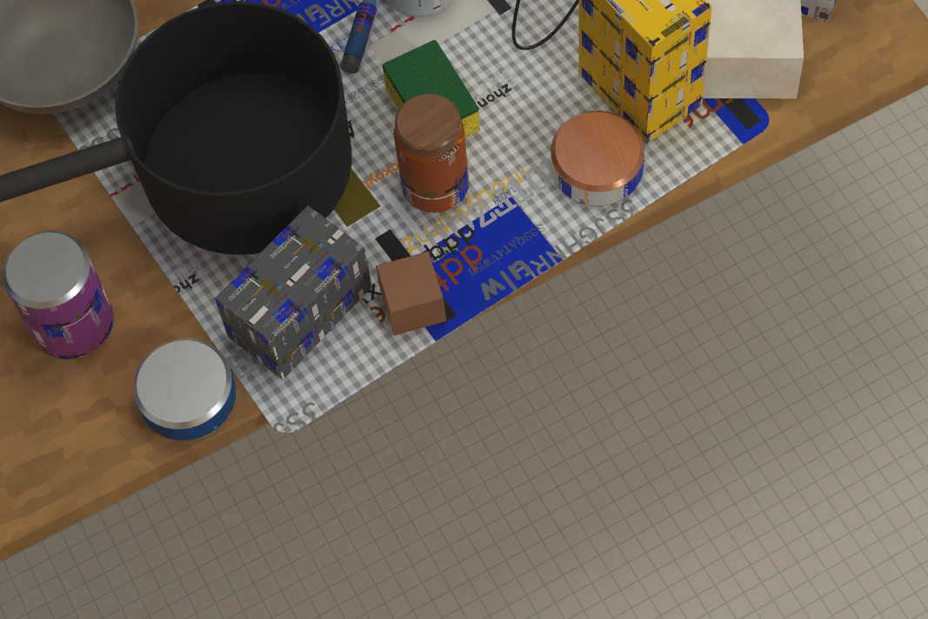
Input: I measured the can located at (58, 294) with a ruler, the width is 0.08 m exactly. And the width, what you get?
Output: 0.08 m
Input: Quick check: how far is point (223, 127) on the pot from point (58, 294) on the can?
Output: about 0.3 m
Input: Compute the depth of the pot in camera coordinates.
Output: about 2.11 m
